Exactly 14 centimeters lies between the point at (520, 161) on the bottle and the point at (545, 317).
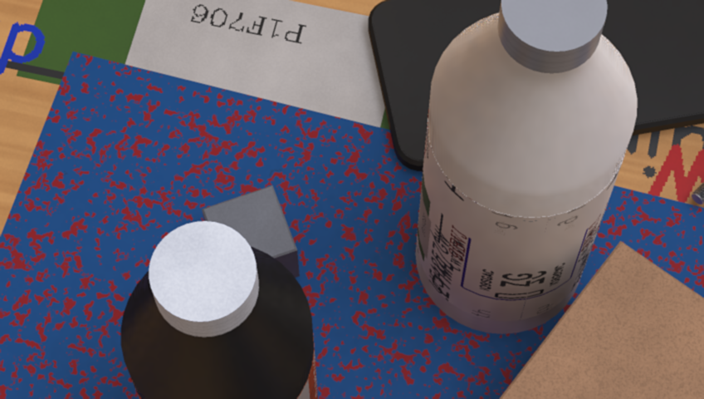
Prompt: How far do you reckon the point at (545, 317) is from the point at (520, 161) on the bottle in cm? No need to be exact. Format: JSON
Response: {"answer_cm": 14}

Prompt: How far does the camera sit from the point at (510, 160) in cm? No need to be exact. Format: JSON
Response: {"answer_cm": 50}

